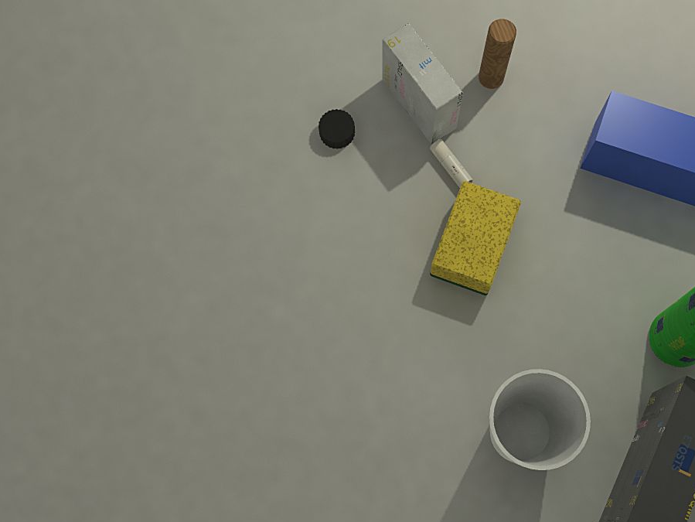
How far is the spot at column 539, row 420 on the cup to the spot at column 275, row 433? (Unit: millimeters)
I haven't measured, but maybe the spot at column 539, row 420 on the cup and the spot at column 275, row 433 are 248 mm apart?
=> about 231 mm
